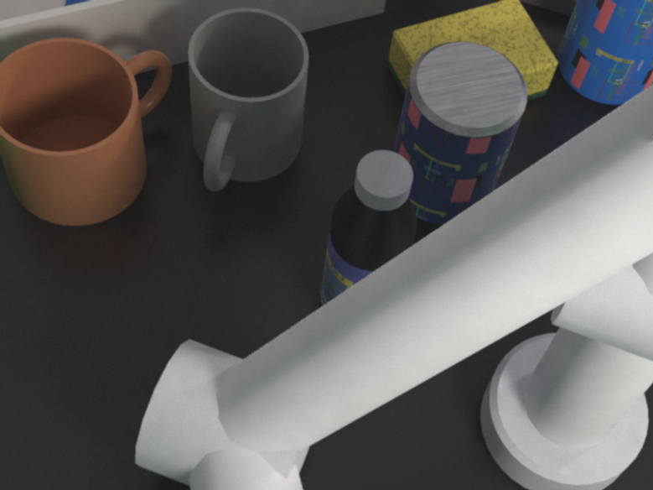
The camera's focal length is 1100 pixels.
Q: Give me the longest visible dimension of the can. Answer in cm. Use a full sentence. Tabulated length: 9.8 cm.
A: The overall length of the can works out to 9.8 cm.
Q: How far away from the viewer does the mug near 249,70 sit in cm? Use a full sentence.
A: The distance between the lens and the mug near 249,70 is 59.4 cm.
